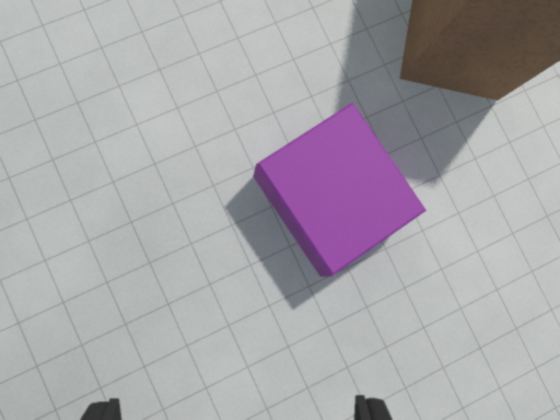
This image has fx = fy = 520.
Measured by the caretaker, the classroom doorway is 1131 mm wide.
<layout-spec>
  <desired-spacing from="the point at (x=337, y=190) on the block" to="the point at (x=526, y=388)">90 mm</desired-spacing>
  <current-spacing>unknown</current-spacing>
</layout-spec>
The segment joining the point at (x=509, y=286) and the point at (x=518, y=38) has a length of 90 mm.
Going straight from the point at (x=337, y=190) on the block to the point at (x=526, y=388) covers 104 mm.
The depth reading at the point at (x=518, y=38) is 157 mm.
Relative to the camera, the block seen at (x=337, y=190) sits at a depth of 169 mm.
